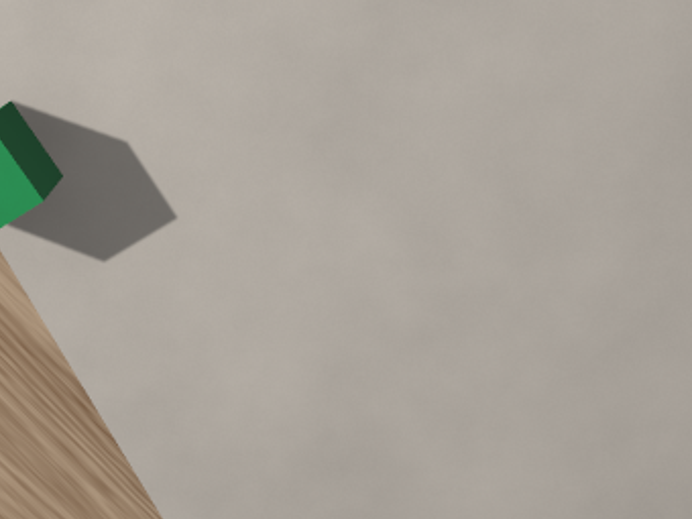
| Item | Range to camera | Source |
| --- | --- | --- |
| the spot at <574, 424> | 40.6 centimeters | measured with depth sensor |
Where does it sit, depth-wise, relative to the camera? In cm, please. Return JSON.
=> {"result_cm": 40.6}
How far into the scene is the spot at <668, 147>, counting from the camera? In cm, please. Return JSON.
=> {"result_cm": 37.2}
